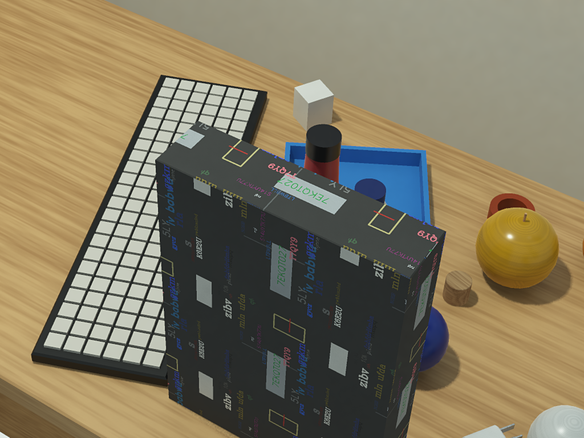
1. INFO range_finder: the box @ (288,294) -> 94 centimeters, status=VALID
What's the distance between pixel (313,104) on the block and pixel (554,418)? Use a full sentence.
The direct distance between pixel (313,104) on the block and pixel (554,418) works out to 53.6 centimeters.
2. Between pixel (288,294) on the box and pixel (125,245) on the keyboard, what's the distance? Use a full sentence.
Taking depth into account, pixel (288,294) on the box and pixel (125,245) on the keyboard are 38.8 centimeters apart.
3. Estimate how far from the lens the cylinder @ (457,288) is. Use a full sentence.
Along the camera's viewing axis, the cylinder @ (457,288) is 124.2 centimeters out.
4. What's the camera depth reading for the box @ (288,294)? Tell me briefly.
The camera is separated from the box @ (288,294) by 94 centimeters.
